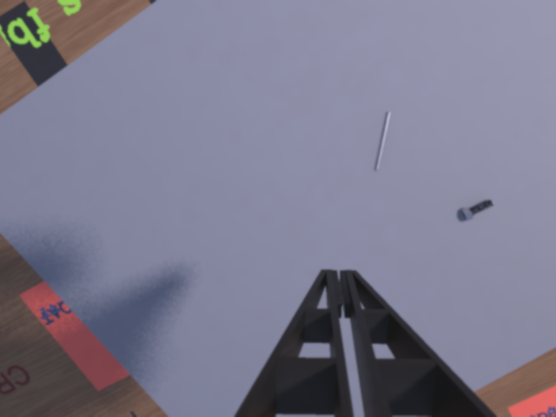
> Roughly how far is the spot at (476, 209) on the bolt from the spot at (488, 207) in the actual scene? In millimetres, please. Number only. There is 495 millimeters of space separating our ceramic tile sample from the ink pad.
9
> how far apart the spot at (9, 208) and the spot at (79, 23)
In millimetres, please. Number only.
144
